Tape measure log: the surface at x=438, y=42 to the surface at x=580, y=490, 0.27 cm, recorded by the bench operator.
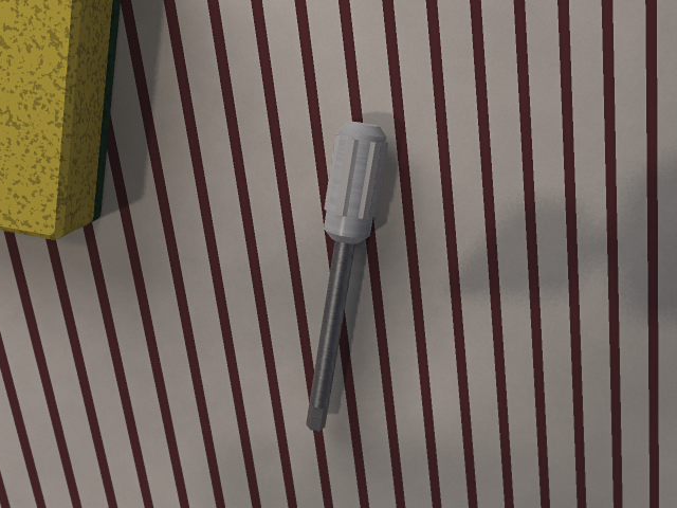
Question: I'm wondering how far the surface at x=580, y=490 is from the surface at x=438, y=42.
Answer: I think there's been a mix-up: it looks like 18.5 cm, not 0.27 cm.

